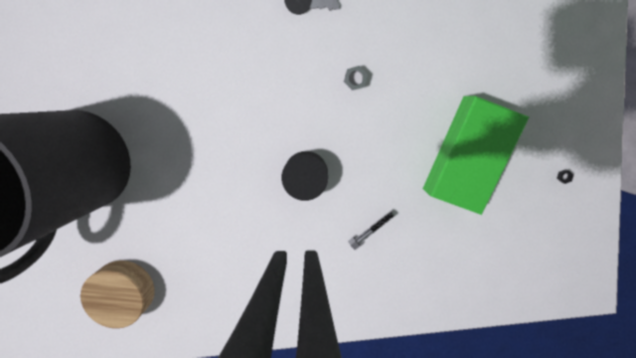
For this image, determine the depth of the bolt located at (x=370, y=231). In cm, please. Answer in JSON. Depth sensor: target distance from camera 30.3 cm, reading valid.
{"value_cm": 30.3}

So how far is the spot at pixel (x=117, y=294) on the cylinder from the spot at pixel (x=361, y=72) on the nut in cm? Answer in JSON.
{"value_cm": 26.3}

